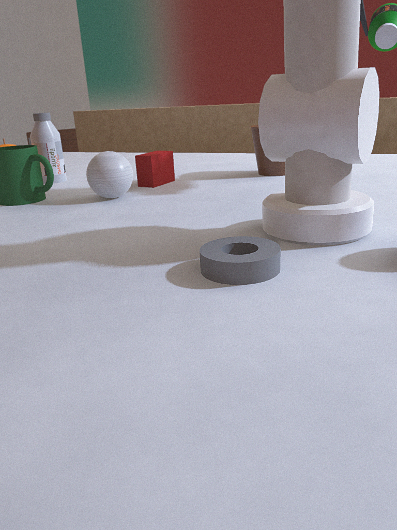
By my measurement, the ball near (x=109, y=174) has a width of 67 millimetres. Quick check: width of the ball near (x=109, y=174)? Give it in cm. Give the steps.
Real size = 6.7 cm, as given
There's nothing to calculate: the width is 6.7 cm.
